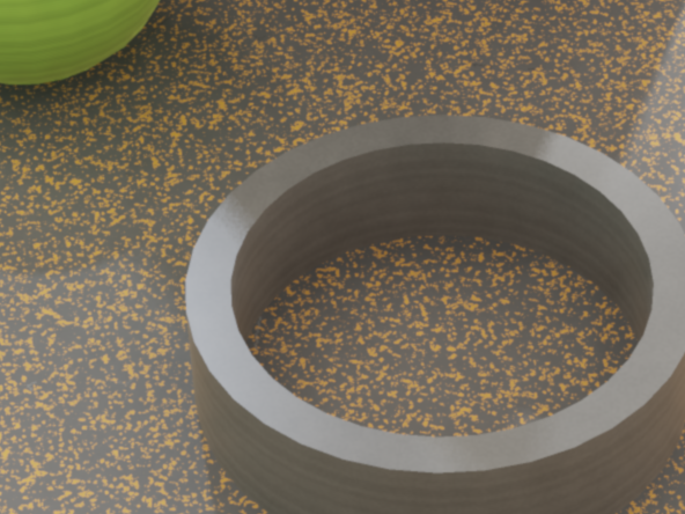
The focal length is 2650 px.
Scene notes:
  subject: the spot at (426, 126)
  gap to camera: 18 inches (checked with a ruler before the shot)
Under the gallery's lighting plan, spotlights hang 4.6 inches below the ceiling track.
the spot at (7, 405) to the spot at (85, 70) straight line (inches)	3.2
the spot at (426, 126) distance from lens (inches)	18
